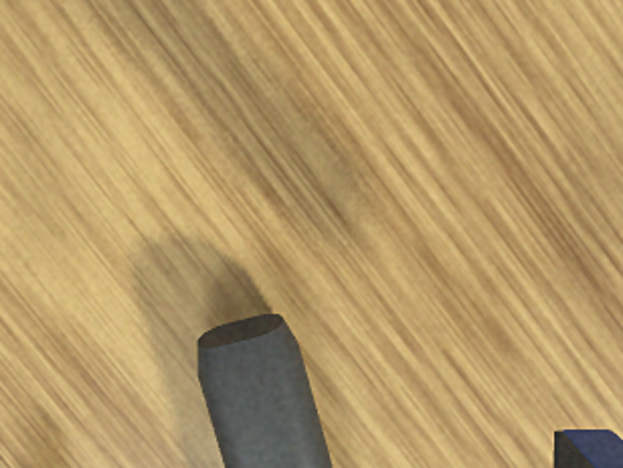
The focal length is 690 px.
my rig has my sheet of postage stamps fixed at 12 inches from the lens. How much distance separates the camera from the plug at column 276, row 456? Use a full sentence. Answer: The distance between the lens and the plug at column 276, row 456 is 5.5 inches.
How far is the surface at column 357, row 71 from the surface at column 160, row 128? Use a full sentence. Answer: Between the surface at column 357, row 71 and the surface at column 160, row 128, the distance is 1.6 inches.
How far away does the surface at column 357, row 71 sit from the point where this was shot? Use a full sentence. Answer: The surface at column 357, row 71 sits 5.4 inches from the camera.
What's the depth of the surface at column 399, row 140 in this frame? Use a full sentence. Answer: The camera sees the surface at column 399, row 140 at a depth of 5.5 inches.
